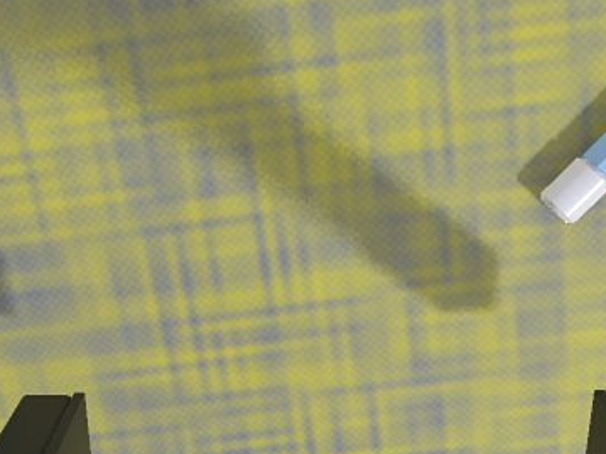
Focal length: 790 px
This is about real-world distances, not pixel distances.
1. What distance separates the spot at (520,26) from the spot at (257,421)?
approx 11.1 centimeters
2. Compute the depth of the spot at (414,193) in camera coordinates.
17.9 centimeters from the camera.
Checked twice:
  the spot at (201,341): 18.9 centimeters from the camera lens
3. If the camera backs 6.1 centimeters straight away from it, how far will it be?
That comes to 25 centimeters.
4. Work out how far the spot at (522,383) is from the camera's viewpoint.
The depth is 19.4 centimeters.
